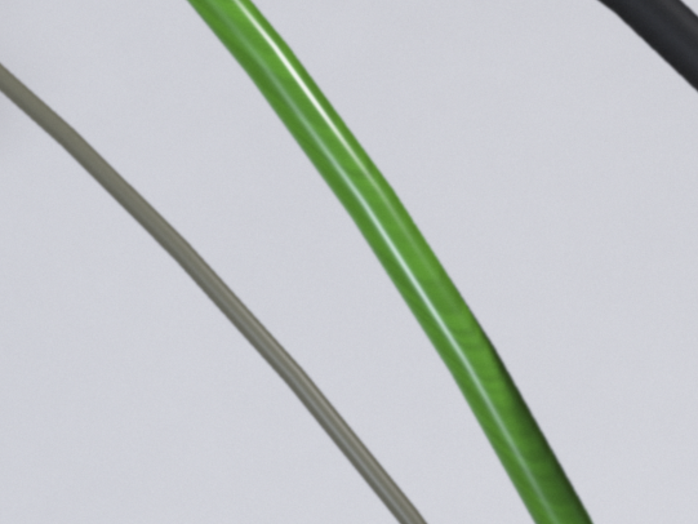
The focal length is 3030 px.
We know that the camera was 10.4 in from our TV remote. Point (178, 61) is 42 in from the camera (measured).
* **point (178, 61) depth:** 42 in
